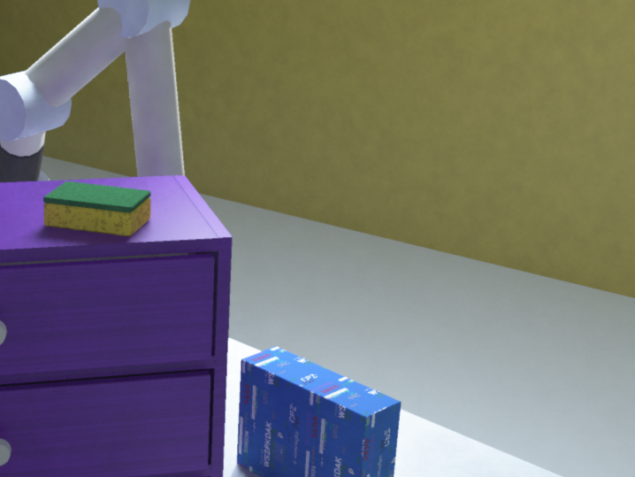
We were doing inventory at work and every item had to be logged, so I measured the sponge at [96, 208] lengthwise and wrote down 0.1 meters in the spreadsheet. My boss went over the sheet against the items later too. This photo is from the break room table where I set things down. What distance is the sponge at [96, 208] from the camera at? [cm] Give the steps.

Real span ≈ 10.0 cm (from the question)
Endpoints: (45, 202), (149, 214)
Span in pixels = √((149 − 45)² + (214 − 202)²) = 105 px
Focal length ≈ 1240 px
Distance from the camera = focal length × real span / span in pixels = 1240 × 10.0 / 105 = 118.1 cm
